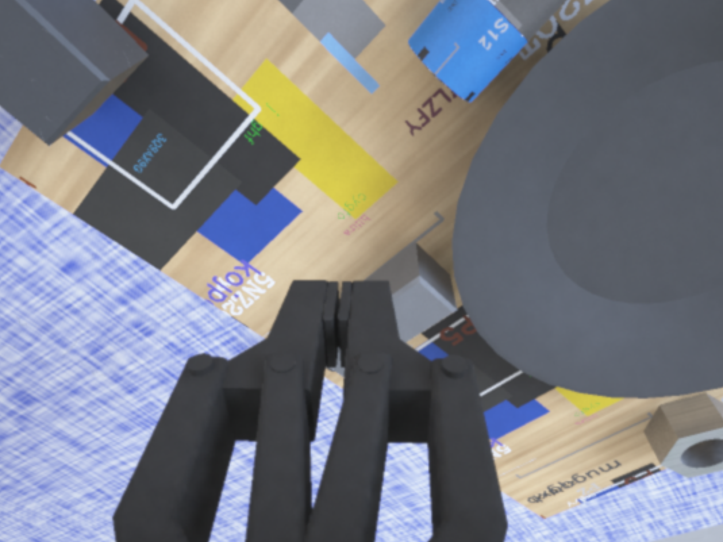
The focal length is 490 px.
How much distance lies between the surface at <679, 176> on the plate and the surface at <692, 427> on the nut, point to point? ~136 millimeters
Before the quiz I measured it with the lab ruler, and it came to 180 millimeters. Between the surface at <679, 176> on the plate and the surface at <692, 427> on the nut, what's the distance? Straight line: 180 millimeters.
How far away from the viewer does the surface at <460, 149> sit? That's 231 millimeters.
